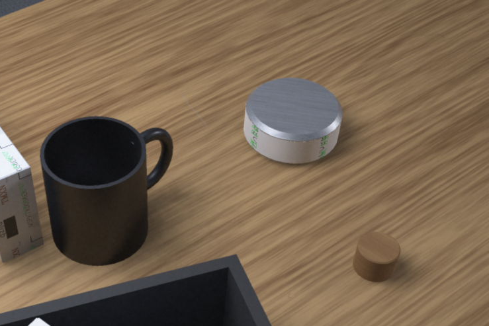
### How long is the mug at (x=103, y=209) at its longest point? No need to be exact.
0.12 m end to end.

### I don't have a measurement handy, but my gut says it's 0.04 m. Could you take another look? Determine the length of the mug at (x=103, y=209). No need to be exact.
It comes to about 0.12 m.

